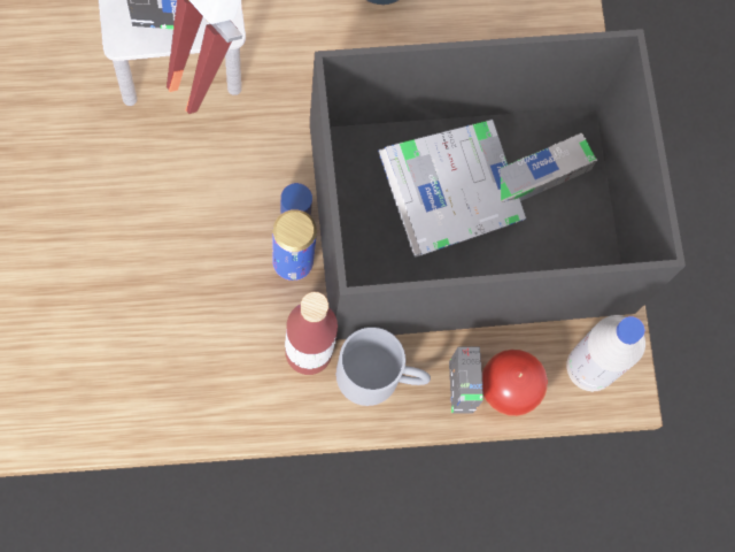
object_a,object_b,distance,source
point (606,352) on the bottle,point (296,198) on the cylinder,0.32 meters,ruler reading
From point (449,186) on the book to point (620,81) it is 0.19 meters.
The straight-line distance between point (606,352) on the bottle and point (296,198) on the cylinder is 0.32 meters.
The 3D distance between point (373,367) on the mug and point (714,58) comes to 1.01 meters.
